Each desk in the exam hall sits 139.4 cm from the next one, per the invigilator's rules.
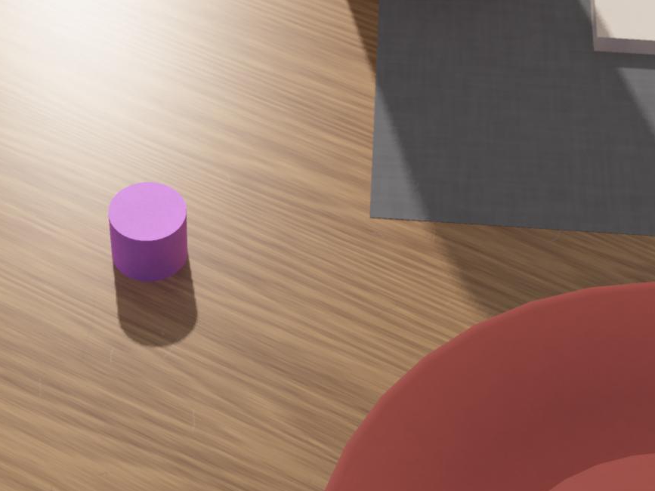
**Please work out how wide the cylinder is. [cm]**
about 2.4 cm

